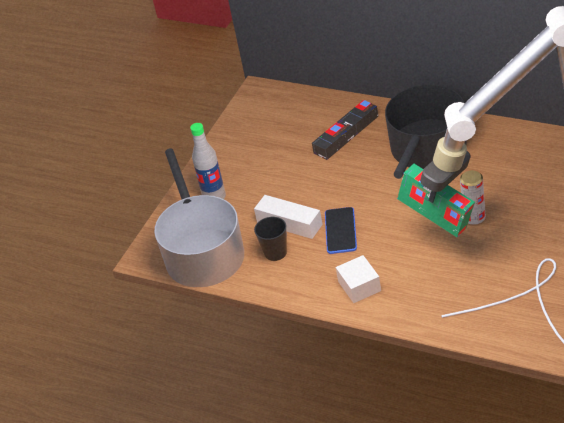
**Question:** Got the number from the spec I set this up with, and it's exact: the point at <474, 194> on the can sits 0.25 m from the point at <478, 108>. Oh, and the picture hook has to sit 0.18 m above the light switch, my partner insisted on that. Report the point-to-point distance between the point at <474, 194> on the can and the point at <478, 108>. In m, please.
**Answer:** 0.25

